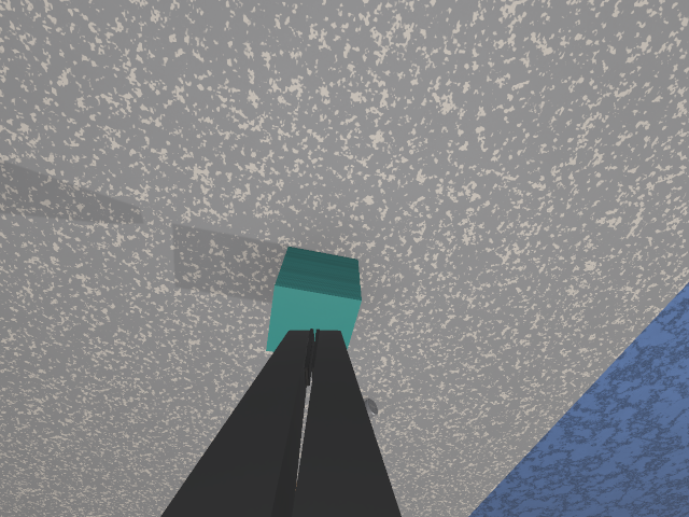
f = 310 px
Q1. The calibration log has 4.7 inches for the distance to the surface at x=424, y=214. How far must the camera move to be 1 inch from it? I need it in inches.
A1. It works out to 3.7 inches.

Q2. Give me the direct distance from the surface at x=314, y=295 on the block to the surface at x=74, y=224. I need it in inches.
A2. 3.9 inches

